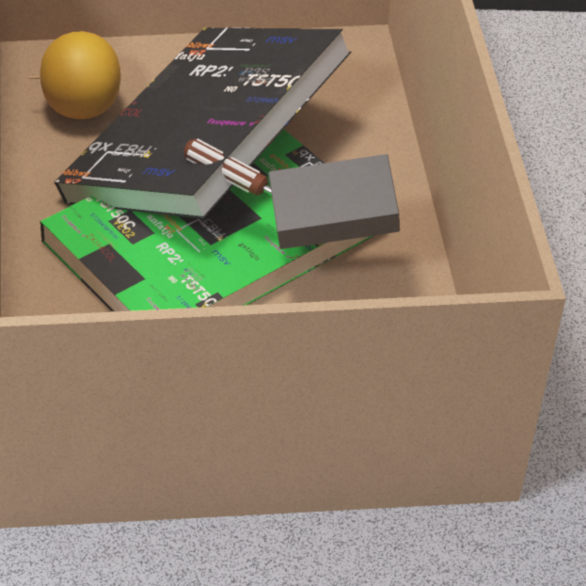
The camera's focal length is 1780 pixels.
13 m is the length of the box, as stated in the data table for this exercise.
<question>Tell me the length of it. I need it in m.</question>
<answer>13 m can't be right. It looks like about 0.1 m.</answer>
